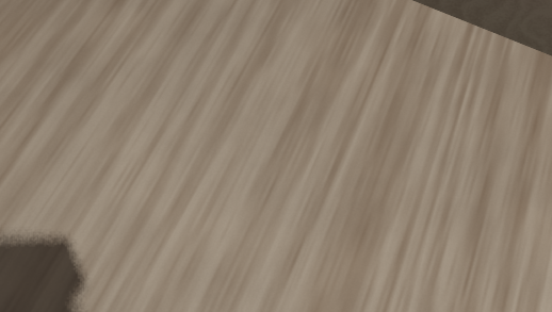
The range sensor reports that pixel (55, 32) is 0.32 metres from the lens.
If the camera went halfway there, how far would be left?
0.16 metres
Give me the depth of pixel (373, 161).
around 0.316 metres
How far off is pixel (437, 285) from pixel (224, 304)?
around 0.095 metres
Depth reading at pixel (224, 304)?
around 0.265 metres
